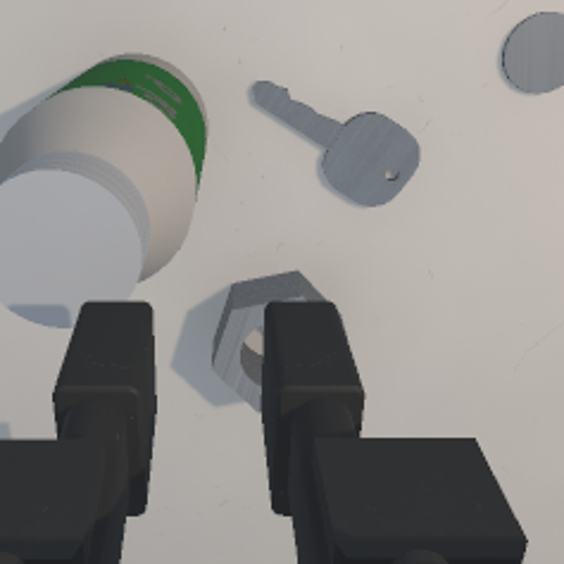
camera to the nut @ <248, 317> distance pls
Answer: 22.1cm or so.
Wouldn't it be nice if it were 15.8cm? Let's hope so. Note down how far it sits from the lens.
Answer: That's 22.1cm.
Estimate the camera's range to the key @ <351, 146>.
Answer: I'd say 21.8cm.
